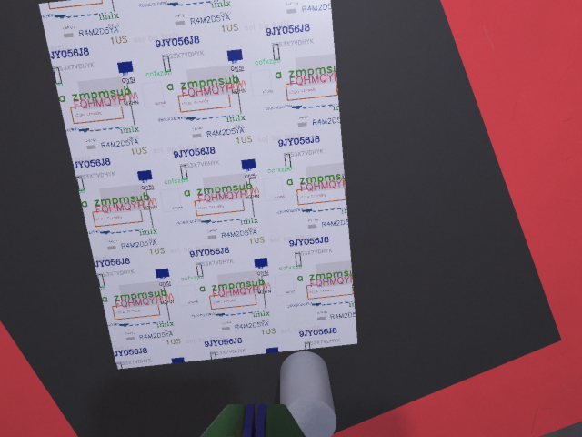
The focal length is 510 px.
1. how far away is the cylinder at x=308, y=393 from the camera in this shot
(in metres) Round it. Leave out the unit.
0.39
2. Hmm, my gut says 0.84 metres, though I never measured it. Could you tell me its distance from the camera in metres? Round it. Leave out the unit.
0.39
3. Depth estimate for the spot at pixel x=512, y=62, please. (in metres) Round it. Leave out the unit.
0.39
